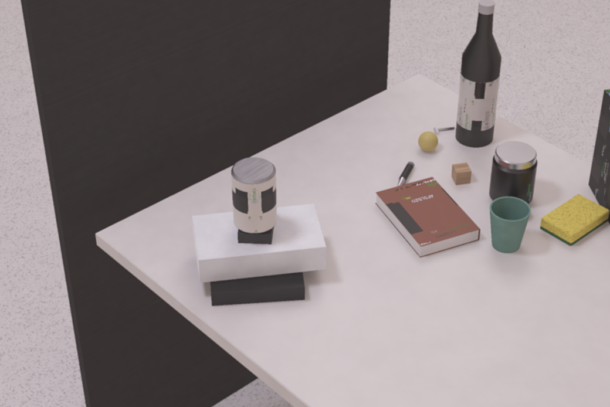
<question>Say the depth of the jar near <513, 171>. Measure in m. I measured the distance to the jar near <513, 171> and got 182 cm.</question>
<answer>1.82 m</answer>
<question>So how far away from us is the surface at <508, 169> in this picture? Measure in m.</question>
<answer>~1.82 m</answer>
